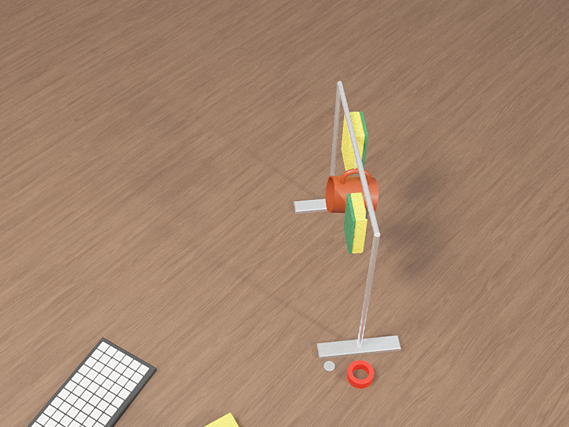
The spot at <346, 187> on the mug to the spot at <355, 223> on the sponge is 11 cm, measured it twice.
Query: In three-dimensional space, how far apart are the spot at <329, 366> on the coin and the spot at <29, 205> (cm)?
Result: 81
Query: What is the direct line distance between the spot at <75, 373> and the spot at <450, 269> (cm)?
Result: 82
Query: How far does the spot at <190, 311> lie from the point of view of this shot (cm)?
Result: 160
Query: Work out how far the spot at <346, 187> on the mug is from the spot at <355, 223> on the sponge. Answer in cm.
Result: 11
